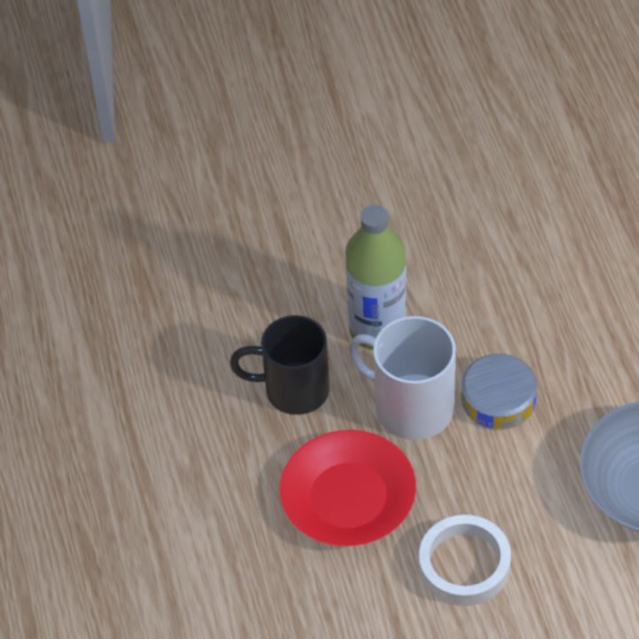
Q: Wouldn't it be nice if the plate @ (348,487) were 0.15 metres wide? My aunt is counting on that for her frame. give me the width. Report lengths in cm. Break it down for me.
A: Depth ≈ 236.4 cm
Endpoints: (280, 488), (415, 488)
Apparent size = 415 − 280 = 135 px
Focal length ≈ 2180 px
Physical size = depth × apparent size ÷ focal length = 236.4 × 135 ÷ 2180 = 14.6 cm
